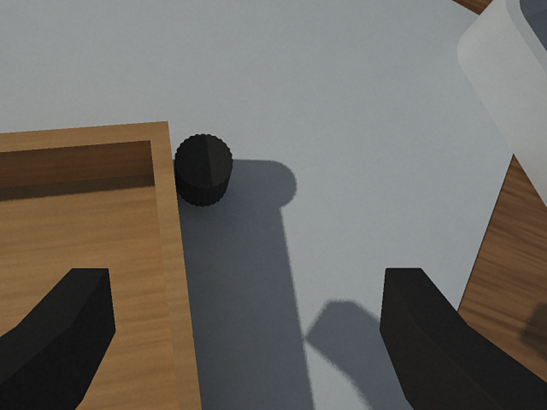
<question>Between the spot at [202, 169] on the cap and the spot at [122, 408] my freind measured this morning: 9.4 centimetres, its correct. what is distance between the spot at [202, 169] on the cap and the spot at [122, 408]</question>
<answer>9.4 centimetres</answer>
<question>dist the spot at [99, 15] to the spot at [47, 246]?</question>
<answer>11 centimetres</answer>
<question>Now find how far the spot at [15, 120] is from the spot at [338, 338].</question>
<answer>16.5 centimetres</answer>
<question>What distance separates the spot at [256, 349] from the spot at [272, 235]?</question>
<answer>4.8 centimetres</answer>
